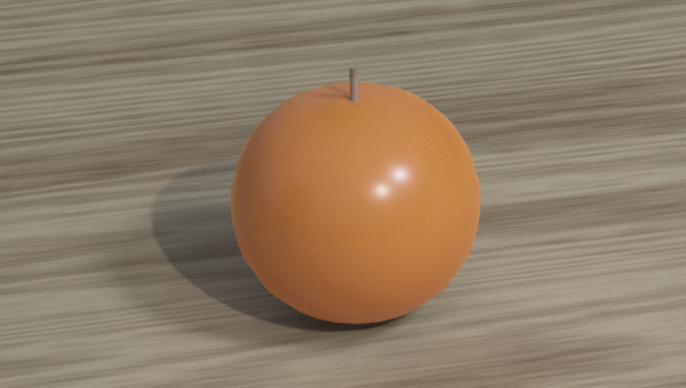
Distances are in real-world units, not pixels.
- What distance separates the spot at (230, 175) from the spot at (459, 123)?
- around 8.1 centimeters
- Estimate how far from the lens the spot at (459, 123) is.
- around 79.3 centimeters
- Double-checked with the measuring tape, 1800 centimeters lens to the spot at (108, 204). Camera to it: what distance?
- 1800 centimeters can't be right. It looks like about 74.8 centimeters.
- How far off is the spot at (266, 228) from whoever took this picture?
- around 65.7 centimeters
